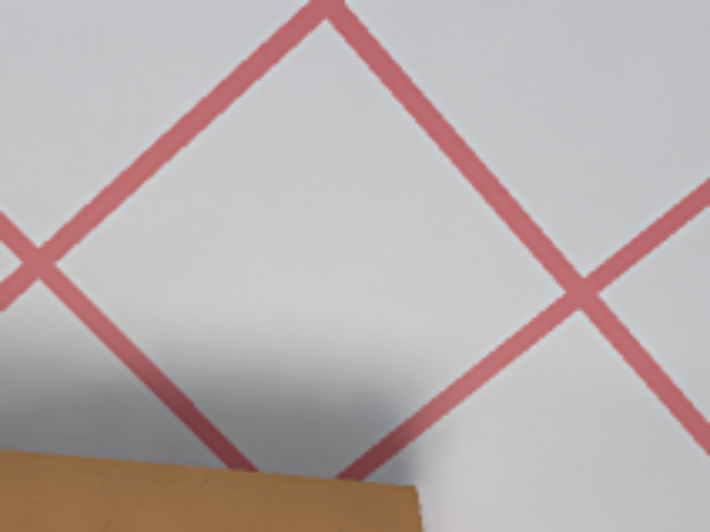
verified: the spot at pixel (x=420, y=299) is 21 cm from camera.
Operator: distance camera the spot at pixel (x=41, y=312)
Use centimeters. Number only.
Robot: 21
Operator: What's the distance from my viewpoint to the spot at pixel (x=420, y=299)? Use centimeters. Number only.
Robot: 21
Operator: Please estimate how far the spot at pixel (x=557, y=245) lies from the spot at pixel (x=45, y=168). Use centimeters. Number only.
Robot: 7
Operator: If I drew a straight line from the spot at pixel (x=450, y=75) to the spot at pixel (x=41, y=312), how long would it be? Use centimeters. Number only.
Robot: 6
